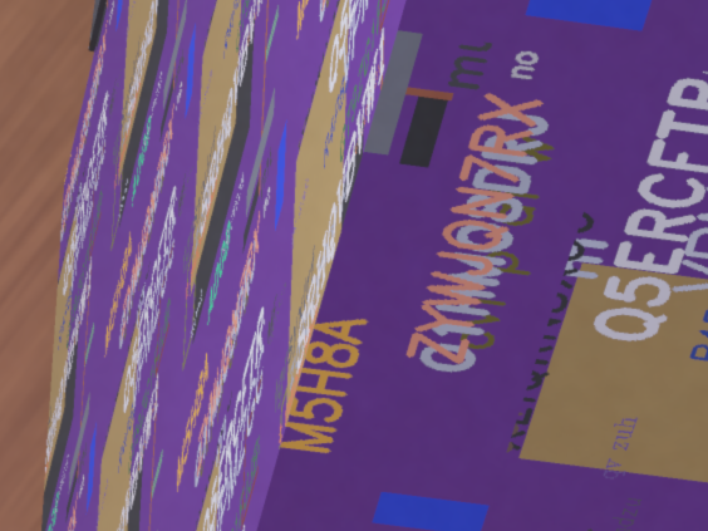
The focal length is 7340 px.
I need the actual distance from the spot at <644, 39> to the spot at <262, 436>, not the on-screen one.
77 mm
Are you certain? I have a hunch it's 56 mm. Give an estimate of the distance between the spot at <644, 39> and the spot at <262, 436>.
77 mm
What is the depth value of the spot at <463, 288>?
639 mm
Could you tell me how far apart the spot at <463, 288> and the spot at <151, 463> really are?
140 mm
